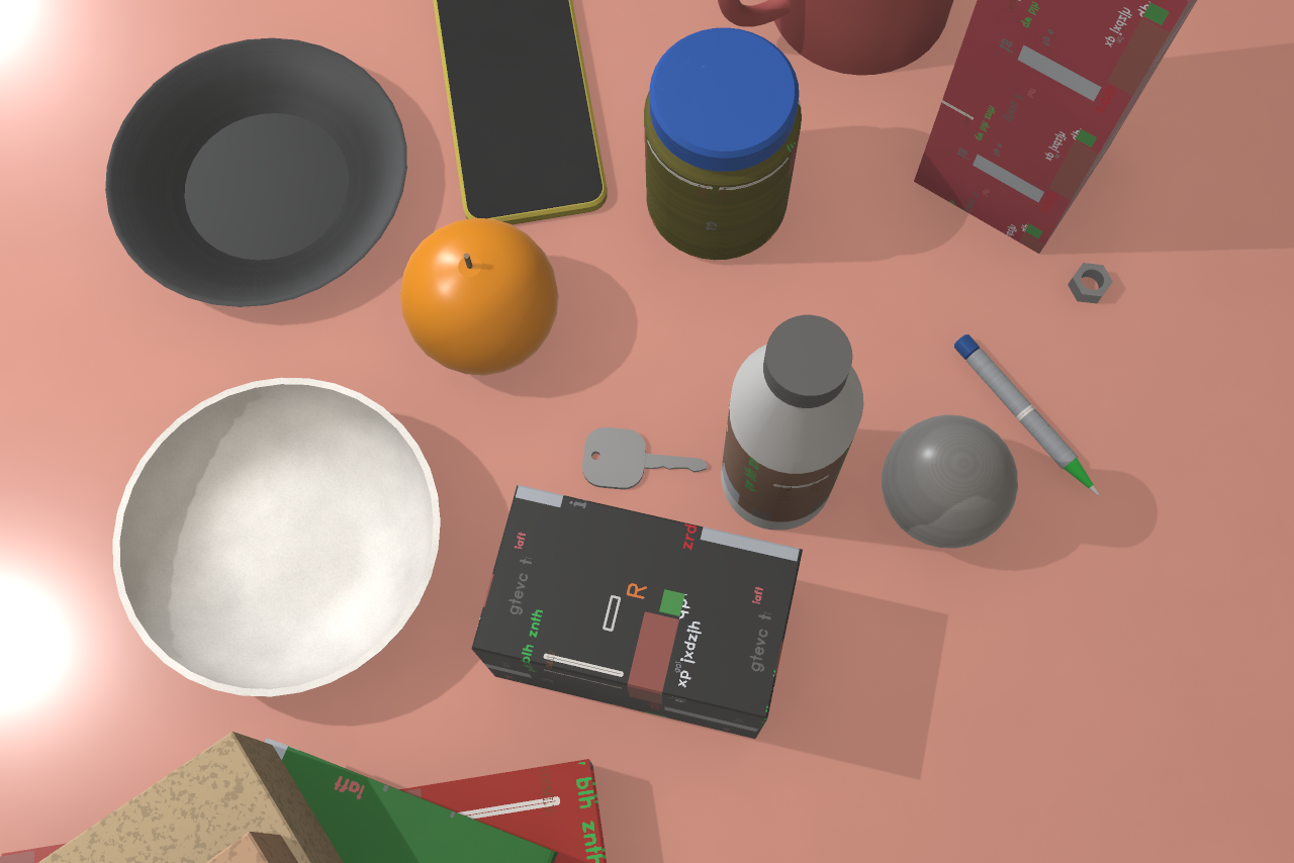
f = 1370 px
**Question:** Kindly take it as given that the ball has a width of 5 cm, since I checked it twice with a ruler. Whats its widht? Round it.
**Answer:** 5 cm.

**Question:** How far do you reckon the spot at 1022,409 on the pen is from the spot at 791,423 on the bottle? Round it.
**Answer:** 15 cm.

